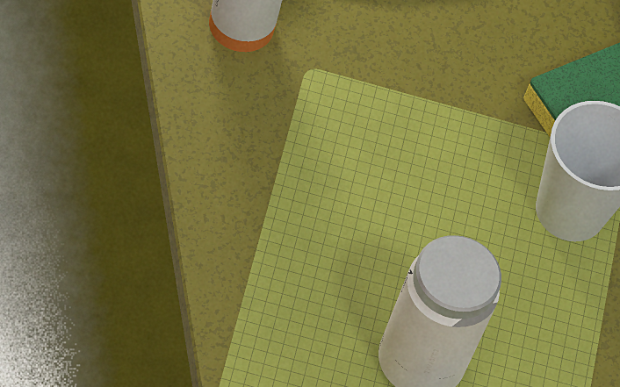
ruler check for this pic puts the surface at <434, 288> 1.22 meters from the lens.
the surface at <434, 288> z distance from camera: 1.22 meters
